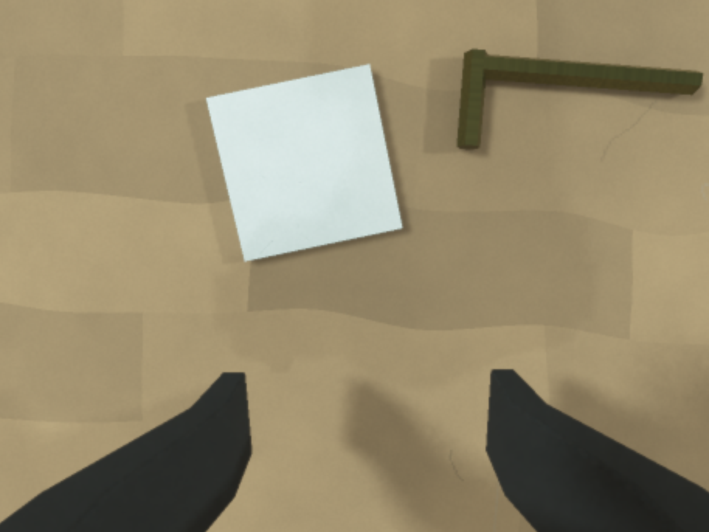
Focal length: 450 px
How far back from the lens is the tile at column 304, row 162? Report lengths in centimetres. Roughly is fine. 14 centimetres
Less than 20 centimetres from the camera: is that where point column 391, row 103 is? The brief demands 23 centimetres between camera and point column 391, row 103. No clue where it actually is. yes
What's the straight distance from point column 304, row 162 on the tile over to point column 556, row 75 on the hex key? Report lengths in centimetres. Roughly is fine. 8 centimetres
